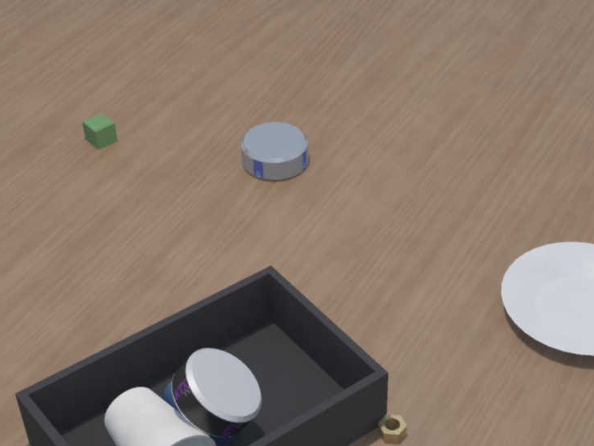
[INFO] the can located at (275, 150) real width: 0.08 metres
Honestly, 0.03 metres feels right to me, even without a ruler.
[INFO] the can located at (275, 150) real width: 0.08 metres
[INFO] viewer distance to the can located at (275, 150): 1.5 metres
